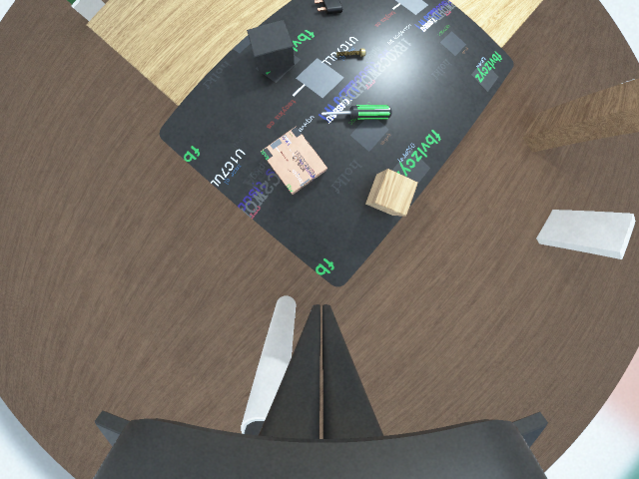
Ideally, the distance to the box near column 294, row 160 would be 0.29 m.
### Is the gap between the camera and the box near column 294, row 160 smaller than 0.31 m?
no

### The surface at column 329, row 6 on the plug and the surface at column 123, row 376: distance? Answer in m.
1.97 m

